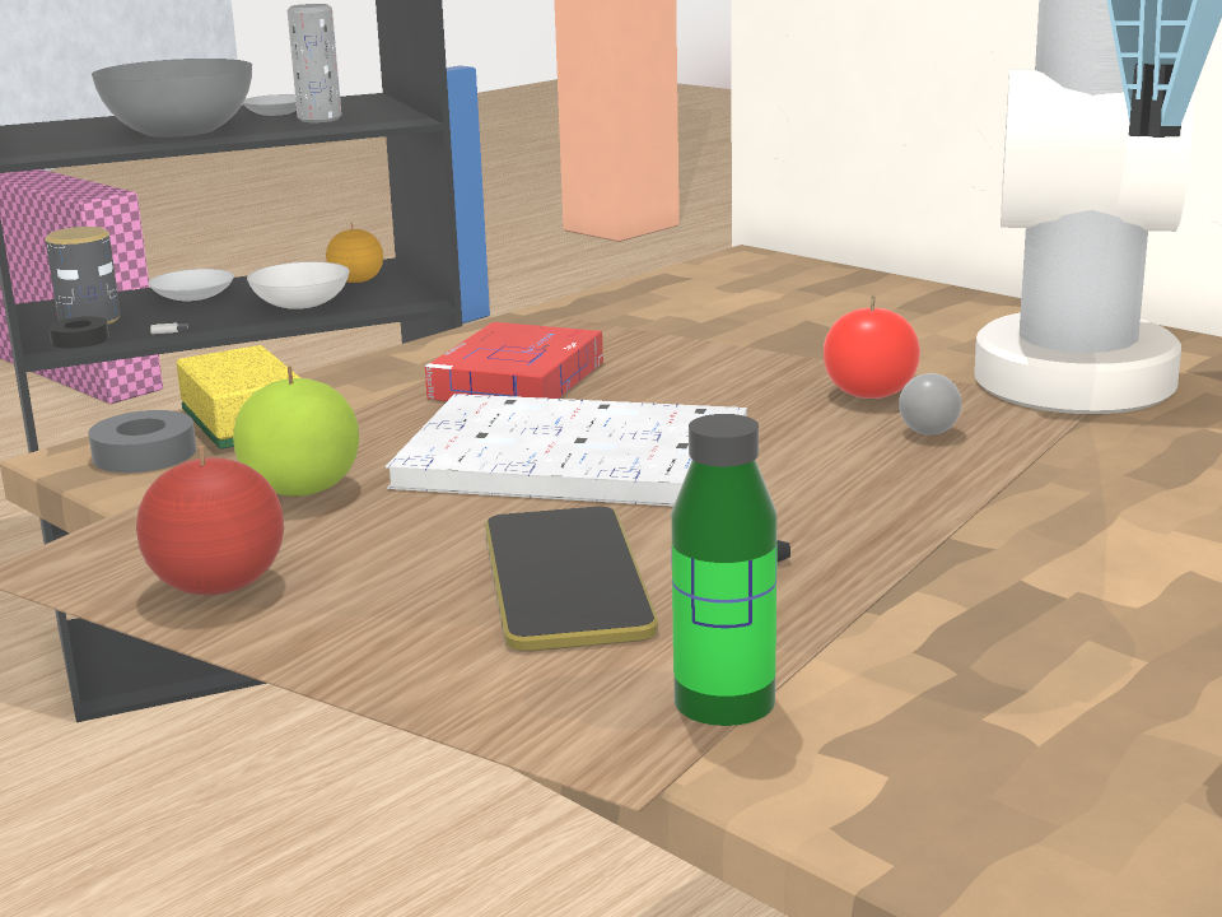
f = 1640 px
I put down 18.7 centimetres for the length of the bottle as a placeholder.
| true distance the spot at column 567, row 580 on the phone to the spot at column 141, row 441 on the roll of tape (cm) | 34 |
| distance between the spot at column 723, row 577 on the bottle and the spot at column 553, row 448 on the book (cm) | 33 |
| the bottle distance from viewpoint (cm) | 70.1 |
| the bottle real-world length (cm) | 13.9 |
